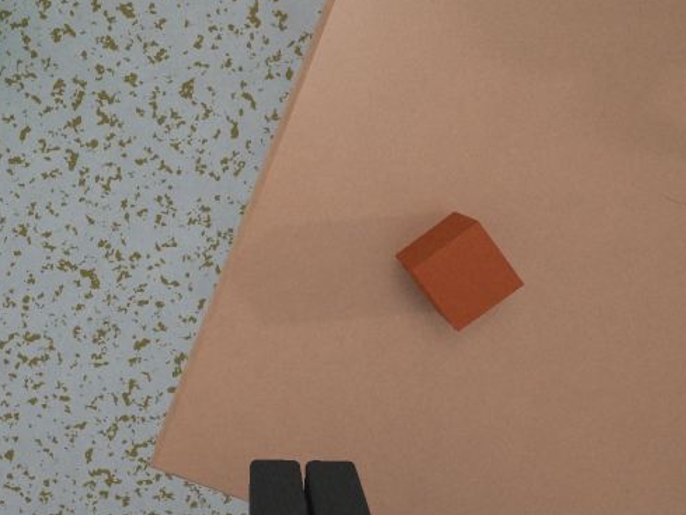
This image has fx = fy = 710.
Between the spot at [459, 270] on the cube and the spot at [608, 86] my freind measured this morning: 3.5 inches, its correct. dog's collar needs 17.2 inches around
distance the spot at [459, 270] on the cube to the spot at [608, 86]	3.5 inches.
